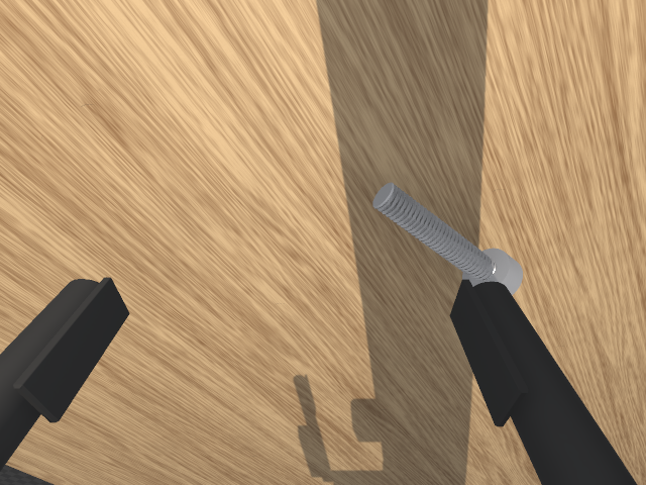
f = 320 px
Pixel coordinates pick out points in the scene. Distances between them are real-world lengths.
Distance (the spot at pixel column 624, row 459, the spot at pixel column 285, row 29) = 632 mm.
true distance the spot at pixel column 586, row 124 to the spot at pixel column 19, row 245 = 409 mm.
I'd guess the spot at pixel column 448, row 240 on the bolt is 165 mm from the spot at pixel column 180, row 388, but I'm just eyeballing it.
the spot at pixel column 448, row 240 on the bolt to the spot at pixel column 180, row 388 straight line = 312 mm.
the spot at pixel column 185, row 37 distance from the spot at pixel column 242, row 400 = 337 mm.
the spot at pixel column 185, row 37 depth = 174 mm.
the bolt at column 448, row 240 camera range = 210 mm.
